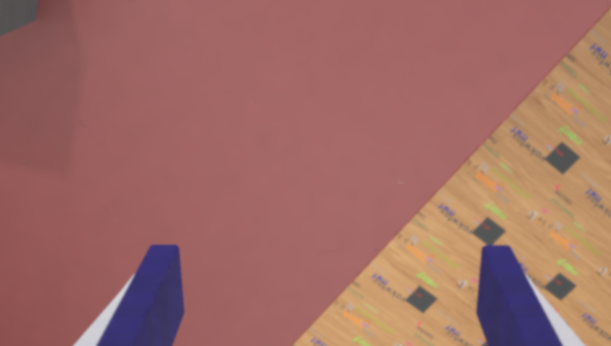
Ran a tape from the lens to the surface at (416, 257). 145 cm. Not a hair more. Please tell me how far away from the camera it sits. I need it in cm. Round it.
145 cm
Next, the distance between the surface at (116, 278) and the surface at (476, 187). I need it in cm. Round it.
roughly 111 cm
